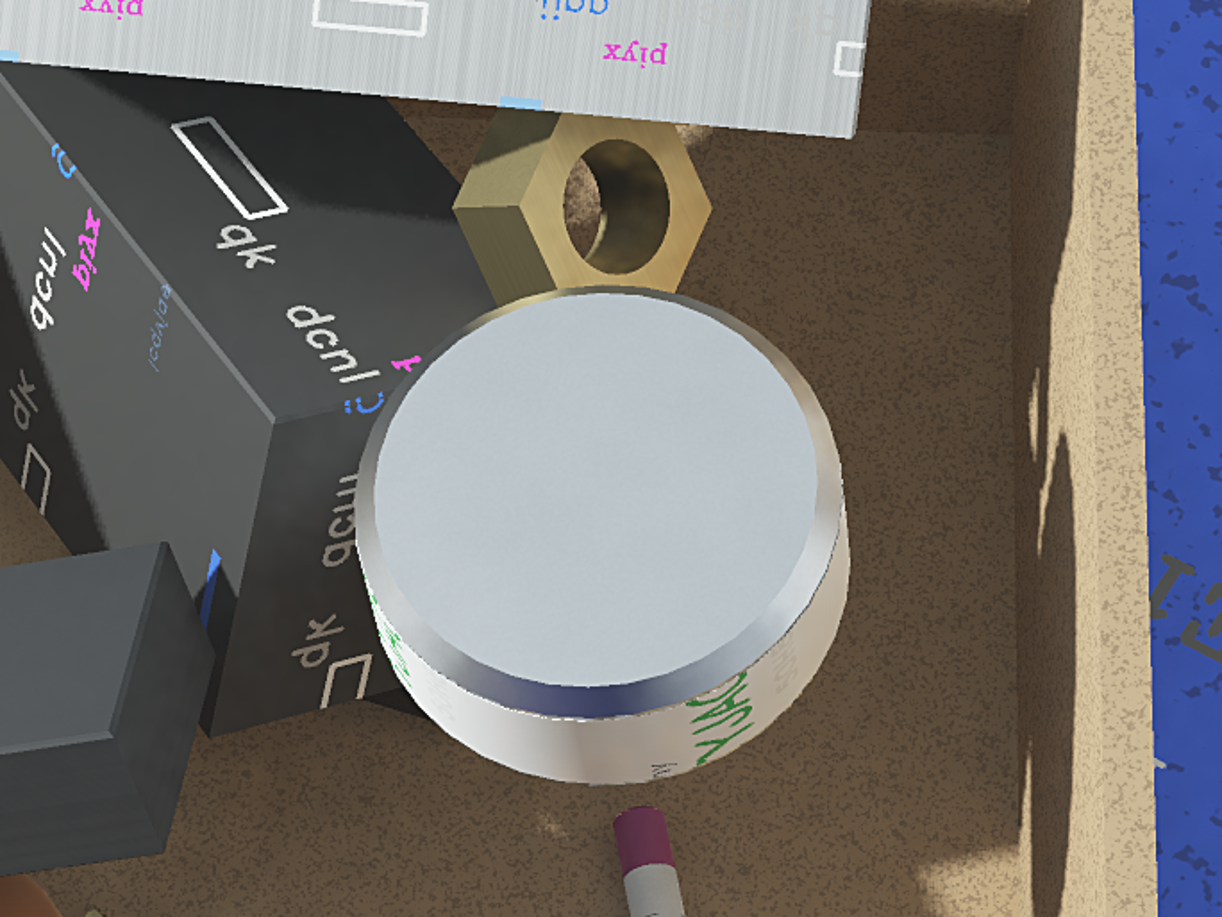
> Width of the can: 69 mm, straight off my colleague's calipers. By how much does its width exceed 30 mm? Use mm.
39
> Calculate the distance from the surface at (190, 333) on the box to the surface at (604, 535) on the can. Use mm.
77
